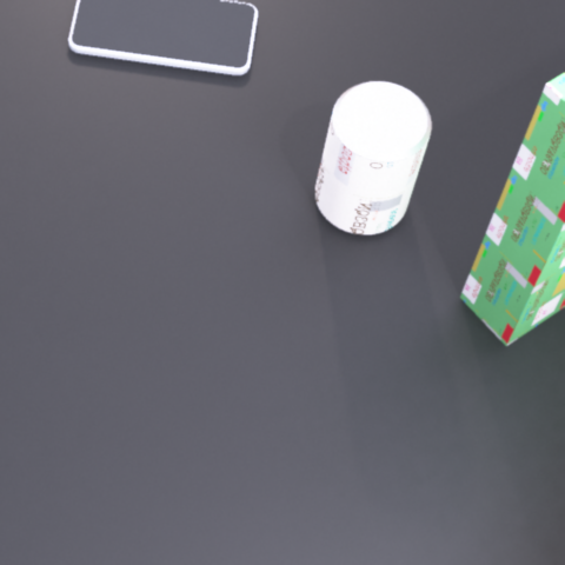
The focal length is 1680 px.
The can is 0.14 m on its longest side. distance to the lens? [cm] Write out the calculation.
Real span = 14.0 cm (given)
Opposite edges: (349, 230), (393, 84)
Span in the image = √((393 - 349)² + (230 - 84)²) = 152 px
Depth = focal length × real span / span in the image = 1680 × 14.0 / 152 = 154.7 cm
